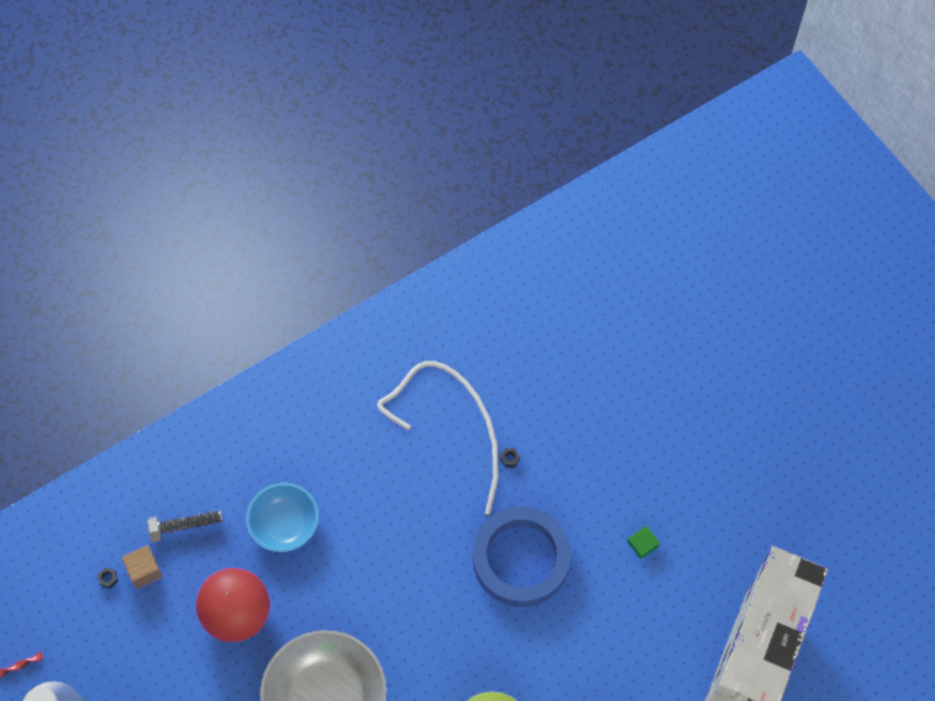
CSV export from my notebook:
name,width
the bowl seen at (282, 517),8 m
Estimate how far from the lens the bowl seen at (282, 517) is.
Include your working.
8 m can't be right, so I'll go by the picture.
Real size ≈ 7.6 cm
Opposite edges: (247, 517), (317, 517)
Size in the image = 317 - 247 = 70 px
Focal length ≈ 1640 px
Depth = focal length · real size / size in the image = 1640 · 7.6 / 70 = 178.1 cm
